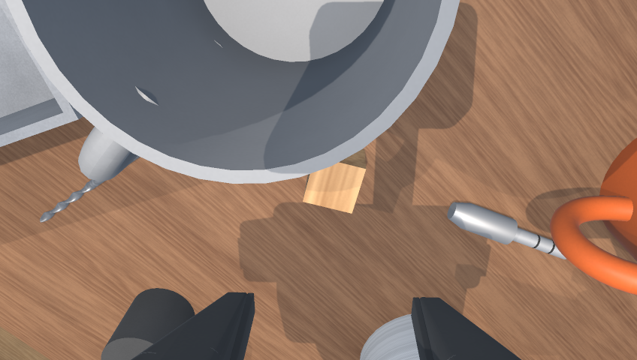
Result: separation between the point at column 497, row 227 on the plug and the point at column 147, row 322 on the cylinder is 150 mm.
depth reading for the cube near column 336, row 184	175 mm
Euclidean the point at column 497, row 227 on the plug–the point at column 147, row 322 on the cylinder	150 mm
